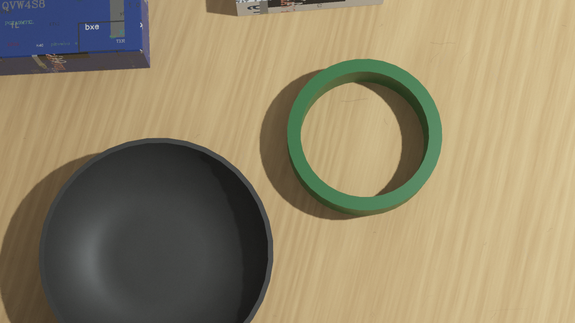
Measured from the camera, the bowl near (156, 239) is 0.654m away.
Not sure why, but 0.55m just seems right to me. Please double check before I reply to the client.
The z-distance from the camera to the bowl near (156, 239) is 0.654m.
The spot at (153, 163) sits 0.65m from the camera.
